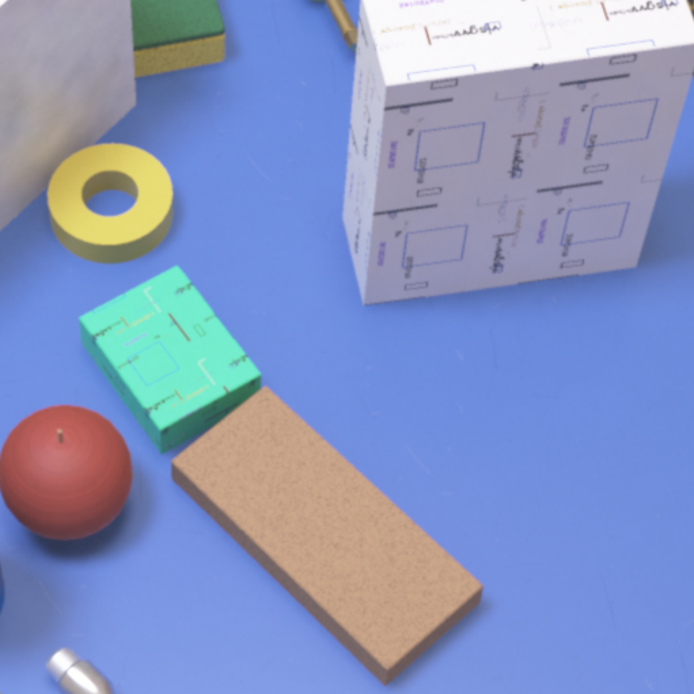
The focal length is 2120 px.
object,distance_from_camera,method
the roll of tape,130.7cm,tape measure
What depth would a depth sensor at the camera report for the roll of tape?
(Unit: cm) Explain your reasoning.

Distance ≈ 130.7 cm (as stated)
No estimate is needed, so the answer is 130.7 cm.
